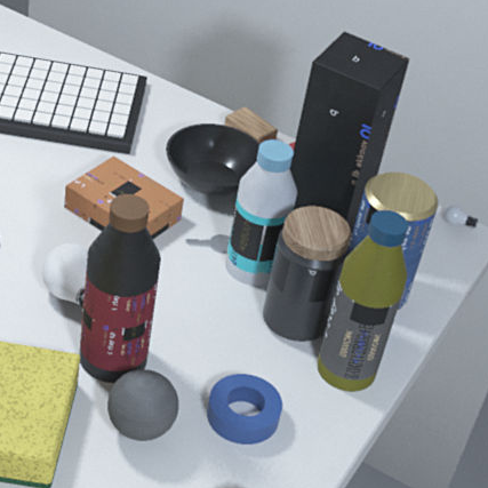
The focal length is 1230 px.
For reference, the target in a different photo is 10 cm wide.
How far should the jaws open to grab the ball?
Probably around 5.5 cm.

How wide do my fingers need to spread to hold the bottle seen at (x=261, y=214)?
That'd be about 4.6 cm.

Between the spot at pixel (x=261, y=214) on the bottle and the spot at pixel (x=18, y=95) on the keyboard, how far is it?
Roughly 34.2 cm in a straight line.

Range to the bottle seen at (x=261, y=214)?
That's 108.6 cm.

